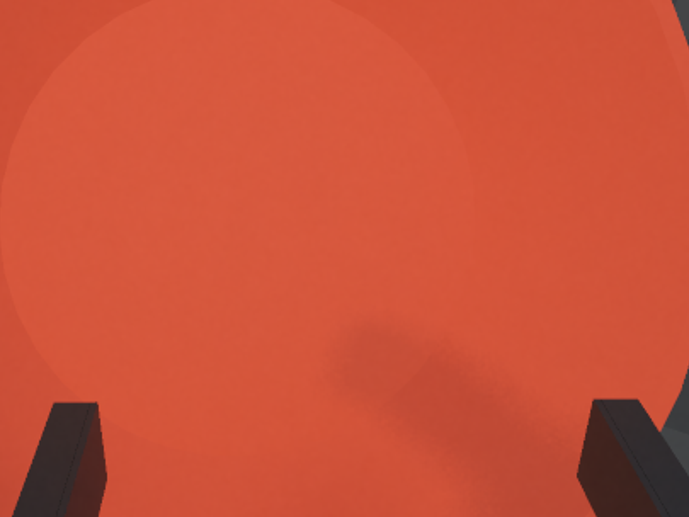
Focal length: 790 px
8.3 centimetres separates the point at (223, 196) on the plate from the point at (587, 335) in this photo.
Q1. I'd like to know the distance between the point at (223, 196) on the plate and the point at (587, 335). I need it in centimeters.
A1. 8.3

